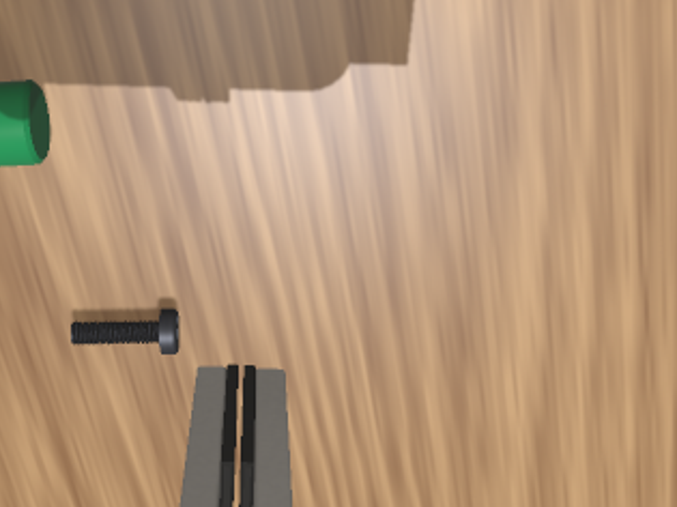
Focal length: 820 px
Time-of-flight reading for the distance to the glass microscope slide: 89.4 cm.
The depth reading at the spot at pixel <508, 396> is 22.5 cm.
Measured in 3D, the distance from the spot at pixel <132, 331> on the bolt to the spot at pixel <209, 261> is 2.6 cm.
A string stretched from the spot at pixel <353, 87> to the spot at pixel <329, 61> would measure 0.8 cm.
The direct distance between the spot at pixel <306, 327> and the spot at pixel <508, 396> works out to 5.7 cm.
